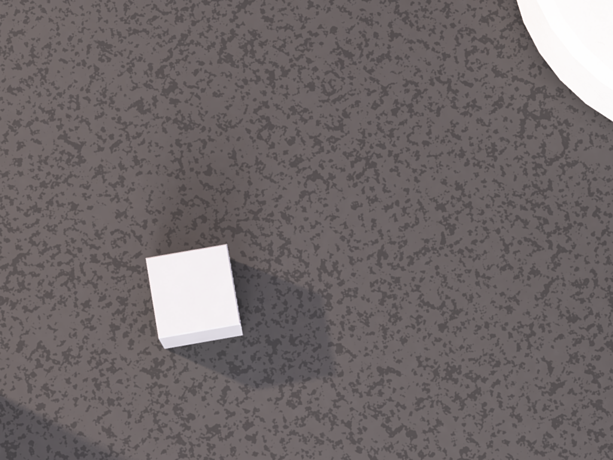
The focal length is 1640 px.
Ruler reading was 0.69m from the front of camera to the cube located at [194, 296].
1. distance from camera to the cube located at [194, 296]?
The depth is 0.69m.
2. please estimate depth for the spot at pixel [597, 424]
It's 0.716m away.
